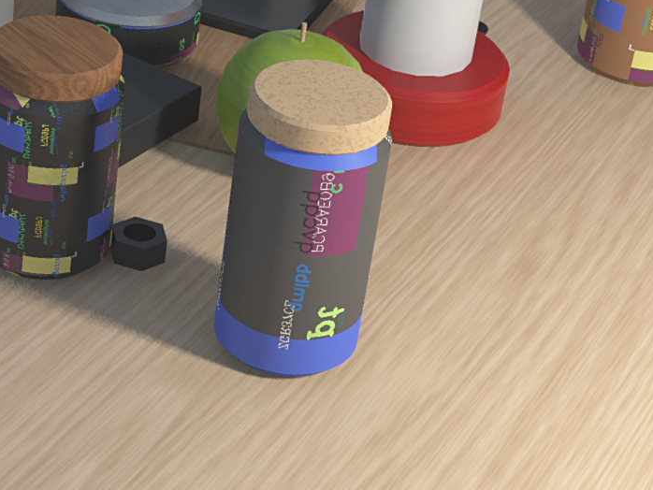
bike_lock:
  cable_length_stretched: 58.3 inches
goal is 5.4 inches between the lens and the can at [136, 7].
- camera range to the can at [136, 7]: 44.7 inches.
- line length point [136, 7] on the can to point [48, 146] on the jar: 9.5 inches.
